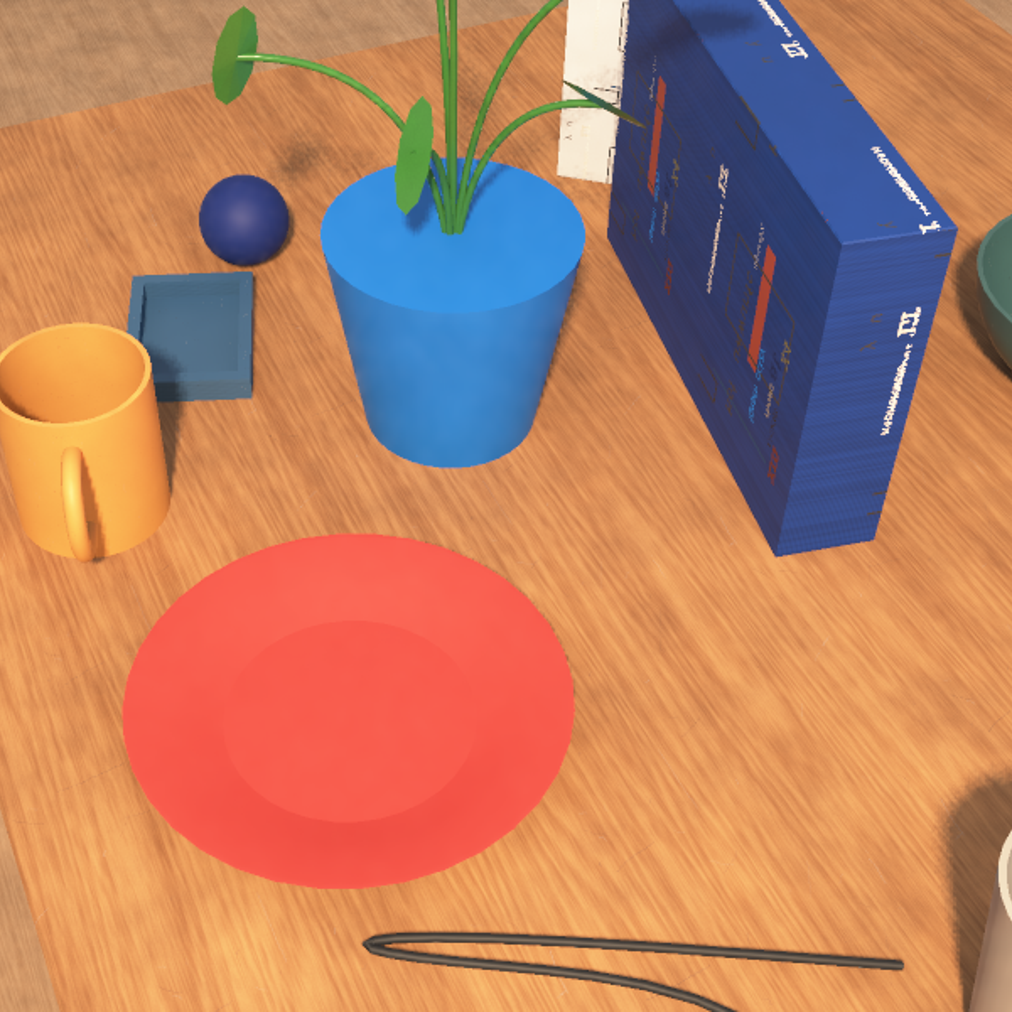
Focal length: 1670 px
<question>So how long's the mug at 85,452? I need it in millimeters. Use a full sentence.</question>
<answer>The span of the mug at 85,452 along its longest direction is 122 millimetres.</answer>
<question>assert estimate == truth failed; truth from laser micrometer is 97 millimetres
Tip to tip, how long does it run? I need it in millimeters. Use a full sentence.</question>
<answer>The true length of the mug at 85,452, not its pixel size, is 97 millimetres.</answer>
